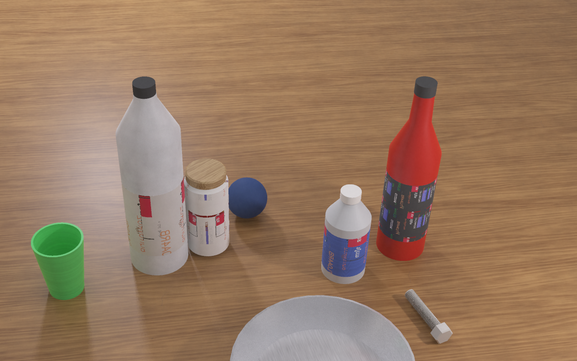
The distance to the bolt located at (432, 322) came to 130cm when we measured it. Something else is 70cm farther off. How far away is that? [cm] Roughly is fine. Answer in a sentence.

Going by the figure you gave, it's 200cm.

